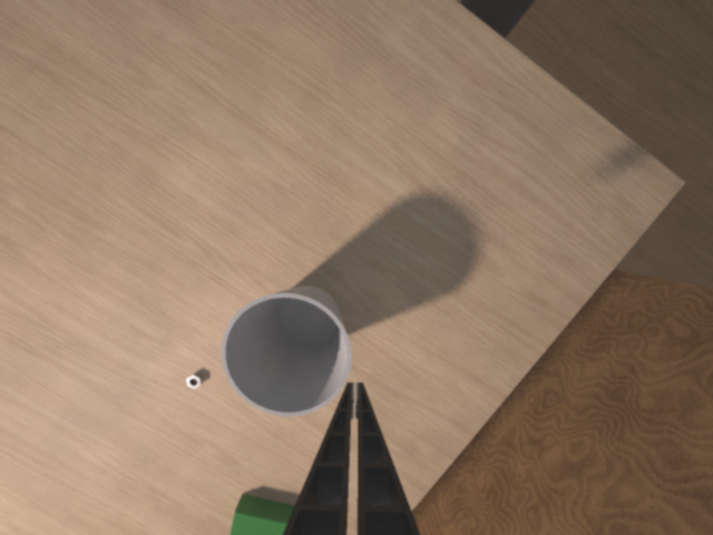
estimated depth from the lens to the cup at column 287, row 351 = 28 centimetres.
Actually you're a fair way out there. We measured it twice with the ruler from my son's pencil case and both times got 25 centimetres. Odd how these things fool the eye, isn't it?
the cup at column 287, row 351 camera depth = 25 centimetres.
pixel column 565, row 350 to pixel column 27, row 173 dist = 71.5 centimetres.
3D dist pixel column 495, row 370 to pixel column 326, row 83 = 27.7 centimetres.
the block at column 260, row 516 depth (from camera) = 27.2 centimetres.
